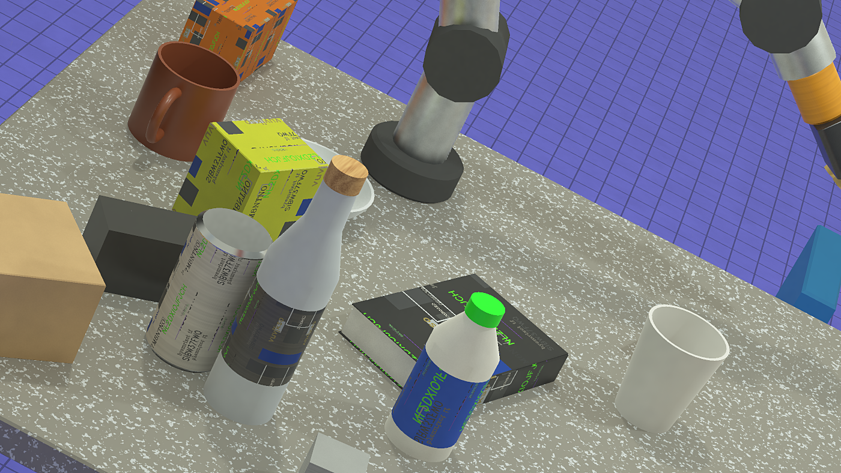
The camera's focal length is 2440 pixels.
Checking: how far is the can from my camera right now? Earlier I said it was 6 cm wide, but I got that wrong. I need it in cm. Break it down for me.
True size ≈ 6.1 cm
Endpoints: (172, 272), (240, 305)
Size in the image = √((240 − 172)² + (305 − 272)²) = 76 px
Distance from the camera = focal length × true size ÷ size in the image = 2440 × 6.1 ÷ 76 = 195.8 cm
